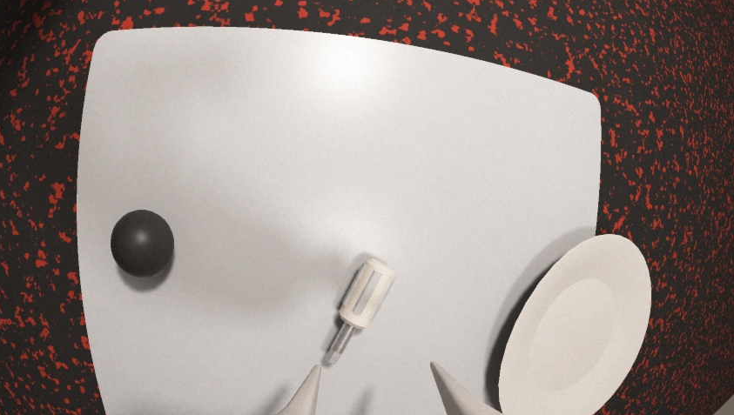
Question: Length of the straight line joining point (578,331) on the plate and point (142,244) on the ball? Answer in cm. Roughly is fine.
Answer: 37 cm

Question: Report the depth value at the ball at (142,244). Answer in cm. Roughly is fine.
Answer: 18 cm

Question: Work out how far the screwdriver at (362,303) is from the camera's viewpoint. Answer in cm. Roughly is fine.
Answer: 22 cm

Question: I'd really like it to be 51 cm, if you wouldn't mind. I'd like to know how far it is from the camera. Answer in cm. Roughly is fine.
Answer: 22 cm

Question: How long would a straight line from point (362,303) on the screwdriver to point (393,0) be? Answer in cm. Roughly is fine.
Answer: 22 cm

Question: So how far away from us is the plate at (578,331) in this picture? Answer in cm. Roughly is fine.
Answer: 29 cm

